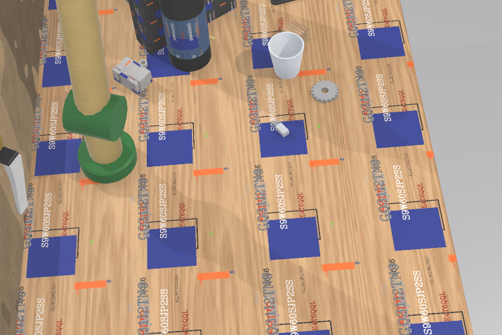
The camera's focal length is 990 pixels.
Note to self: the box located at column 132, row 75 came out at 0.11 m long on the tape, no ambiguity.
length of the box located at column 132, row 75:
0.11 m
